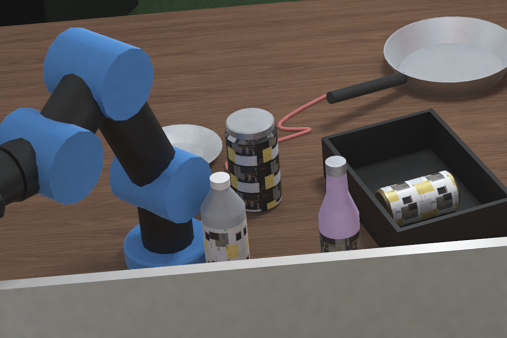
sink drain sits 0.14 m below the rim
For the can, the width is 0.06 m.
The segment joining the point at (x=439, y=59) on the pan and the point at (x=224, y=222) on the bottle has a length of 0.75 m.
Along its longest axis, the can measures 0.12 m.
